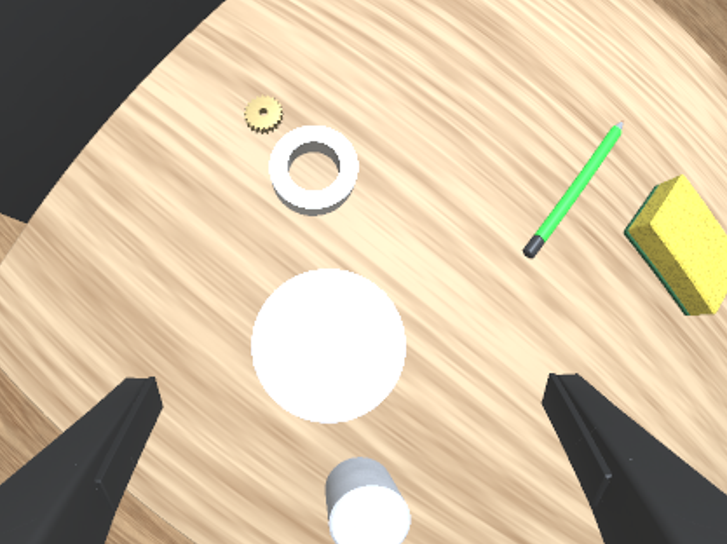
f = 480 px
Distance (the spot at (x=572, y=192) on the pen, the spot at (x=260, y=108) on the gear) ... 219 millimeters
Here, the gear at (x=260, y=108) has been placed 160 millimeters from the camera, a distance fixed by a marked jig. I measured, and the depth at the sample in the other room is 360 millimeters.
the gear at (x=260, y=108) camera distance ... 160 millimeters
